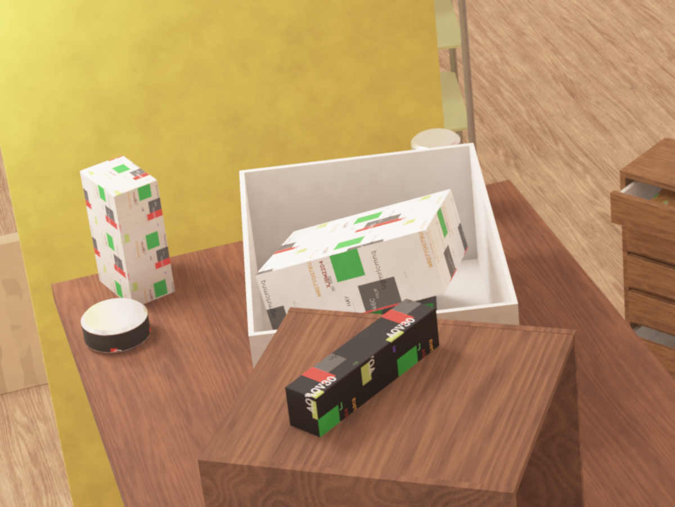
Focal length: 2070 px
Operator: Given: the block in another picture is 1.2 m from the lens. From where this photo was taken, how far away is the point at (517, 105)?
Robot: 5.18 m
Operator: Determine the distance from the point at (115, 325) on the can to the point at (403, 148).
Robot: 0.77 m
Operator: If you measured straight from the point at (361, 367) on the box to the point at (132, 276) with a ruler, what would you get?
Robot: 0.76 m
